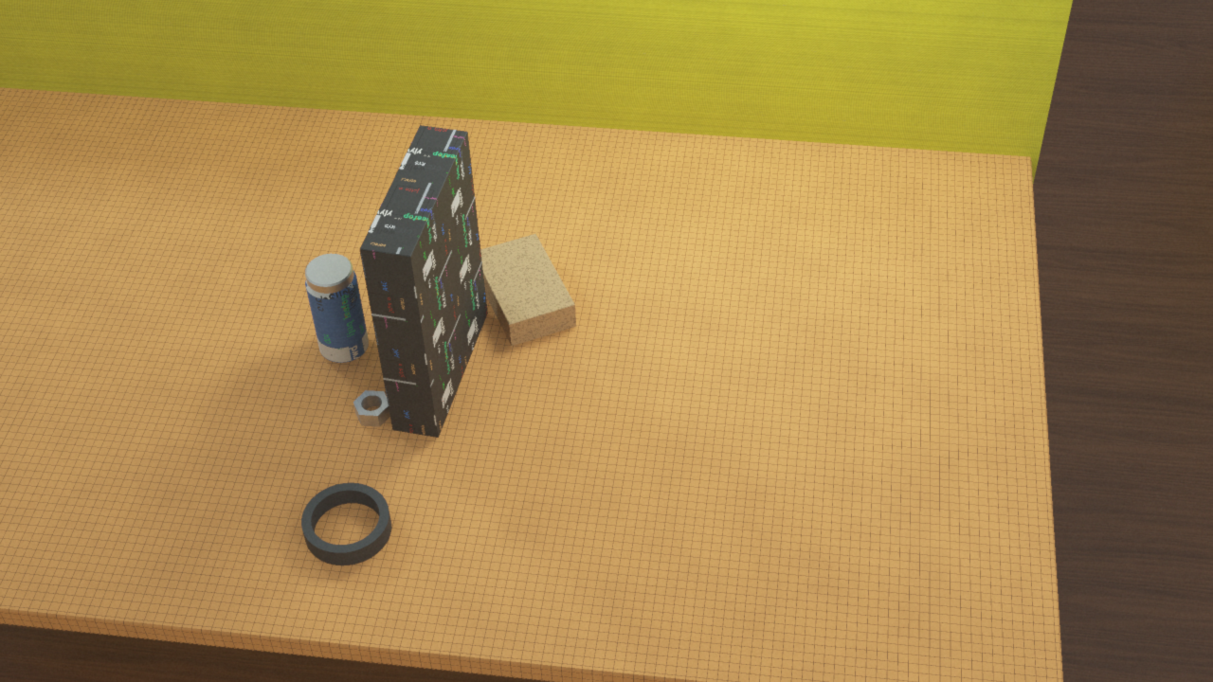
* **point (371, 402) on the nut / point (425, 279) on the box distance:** 24 cm.
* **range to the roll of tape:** 181 cm.
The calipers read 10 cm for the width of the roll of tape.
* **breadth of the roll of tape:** 10 cm.
